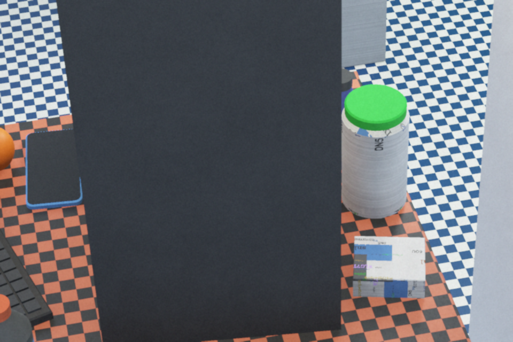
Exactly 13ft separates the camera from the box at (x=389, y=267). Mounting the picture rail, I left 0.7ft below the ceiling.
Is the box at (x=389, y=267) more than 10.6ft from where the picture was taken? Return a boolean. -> true
